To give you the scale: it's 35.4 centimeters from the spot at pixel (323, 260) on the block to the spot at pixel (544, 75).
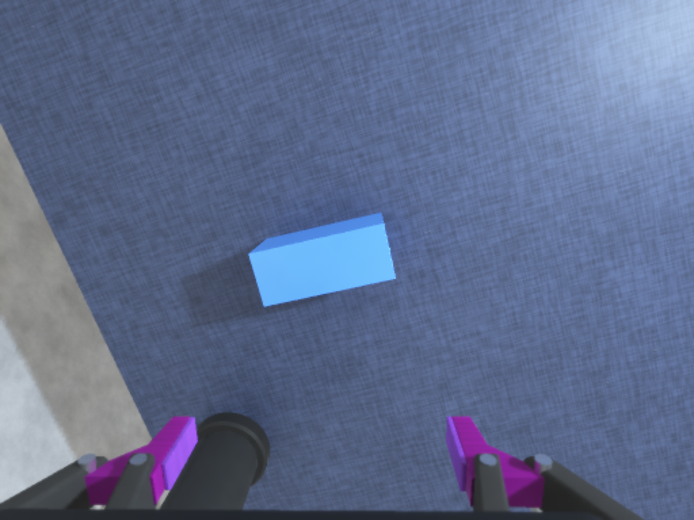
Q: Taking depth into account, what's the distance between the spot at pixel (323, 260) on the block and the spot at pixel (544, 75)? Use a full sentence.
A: Measured in 3D, the distance from the spot at pixel (323, 260) on the block to the spot at pixel (544, 75) is 35.4 centimeters.
